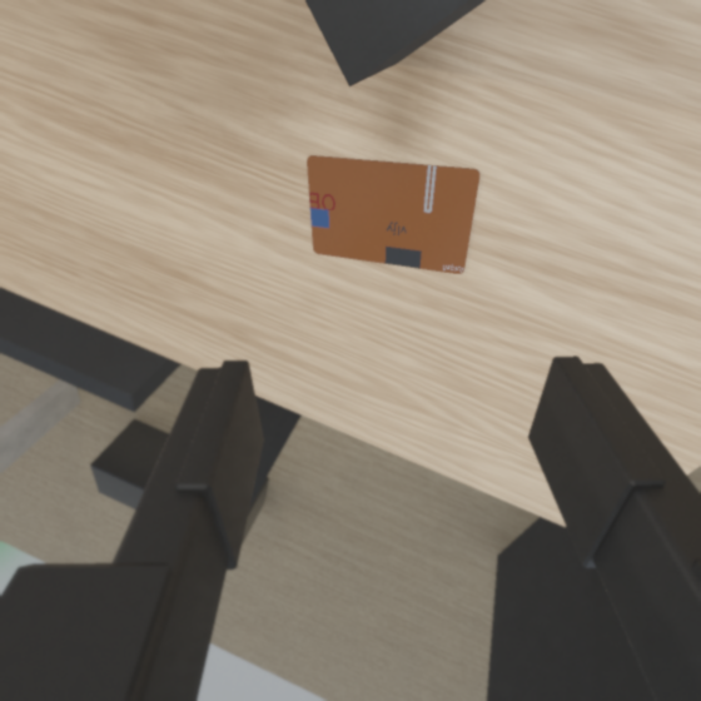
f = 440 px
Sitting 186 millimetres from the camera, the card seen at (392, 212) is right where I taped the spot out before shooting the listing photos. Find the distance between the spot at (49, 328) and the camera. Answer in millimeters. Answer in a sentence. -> The depth of the spot at (49, 328) is 1041 millimetres.
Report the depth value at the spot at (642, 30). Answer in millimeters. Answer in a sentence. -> The camera is separated from the spot at (642, 30) by 129 millimetres.
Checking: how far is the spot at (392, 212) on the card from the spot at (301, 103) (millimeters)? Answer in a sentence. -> Between the spot at (392, 212) on the card and the spot at (301, 103), the distance is 55 millimetres.
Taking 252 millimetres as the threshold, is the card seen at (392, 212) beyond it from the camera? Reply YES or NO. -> NO.
